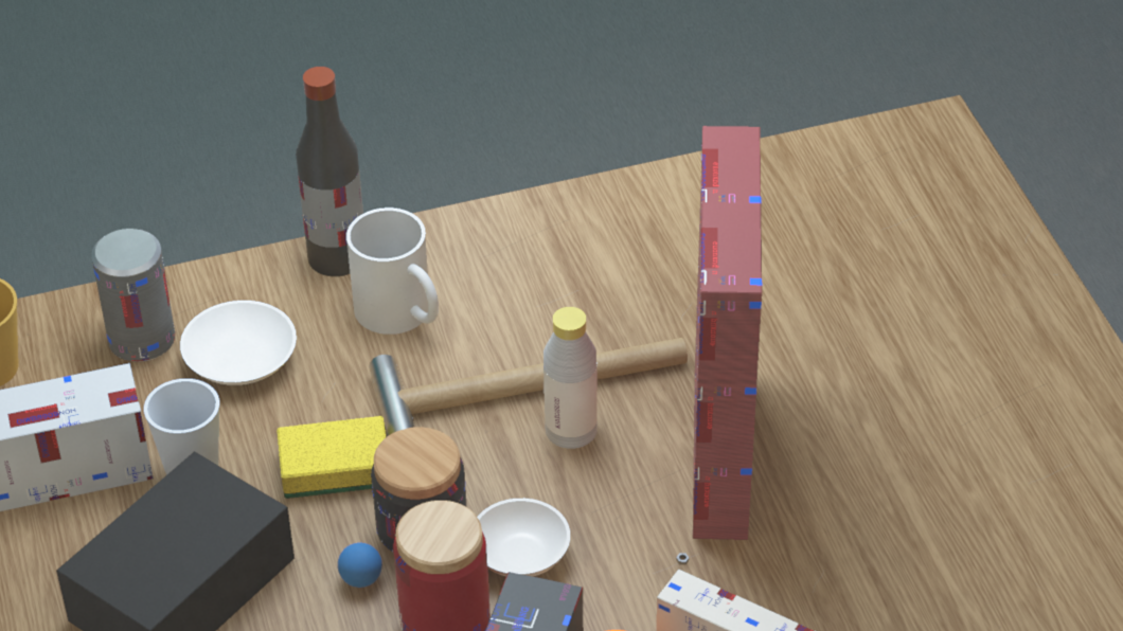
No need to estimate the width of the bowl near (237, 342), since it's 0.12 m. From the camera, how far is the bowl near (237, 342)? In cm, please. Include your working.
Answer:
Physical size = 12.0 cm (as stated)
Endpoints: (180, 343), (295, 343)
Size in the image = 295 - 180 = 115 px
Focal length ≈ 2620 px
Distance from the camera = focal length · physical size / size in the image = 2620 · 12.0 / 115 = 273.4 cm
